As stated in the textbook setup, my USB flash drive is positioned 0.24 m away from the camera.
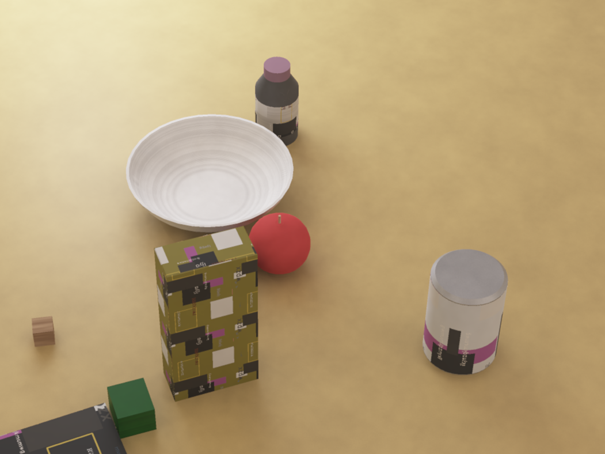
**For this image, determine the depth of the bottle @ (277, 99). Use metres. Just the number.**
1.65

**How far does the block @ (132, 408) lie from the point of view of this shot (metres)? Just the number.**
1.39

